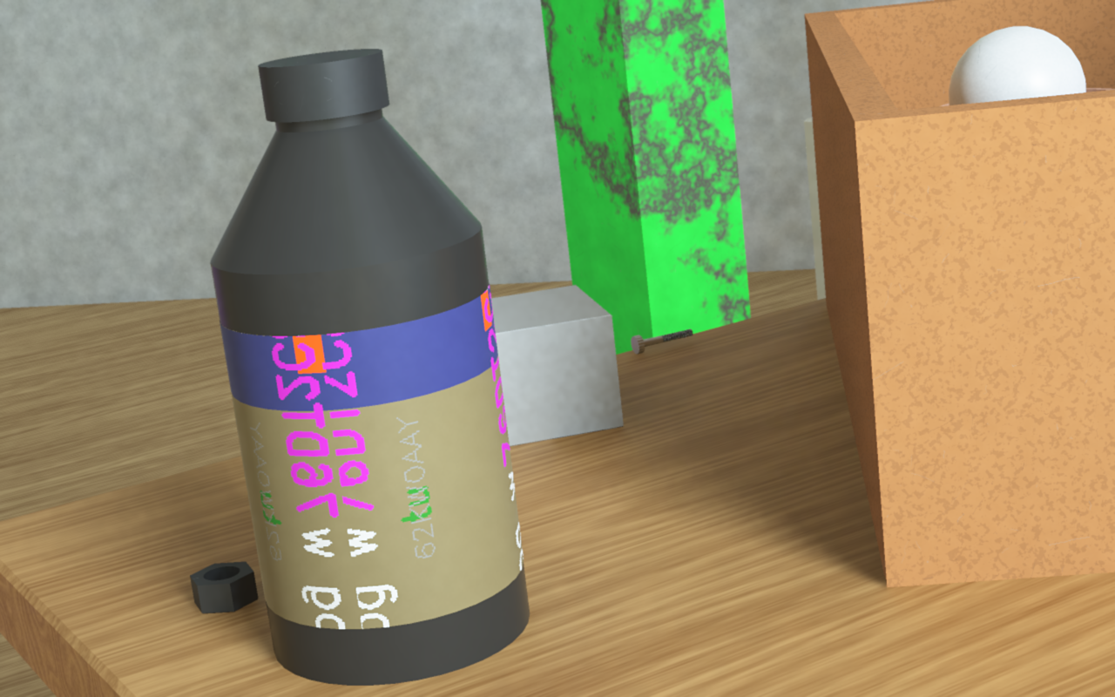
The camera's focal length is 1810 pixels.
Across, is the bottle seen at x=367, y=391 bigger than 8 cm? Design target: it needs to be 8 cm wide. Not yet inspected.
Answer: No
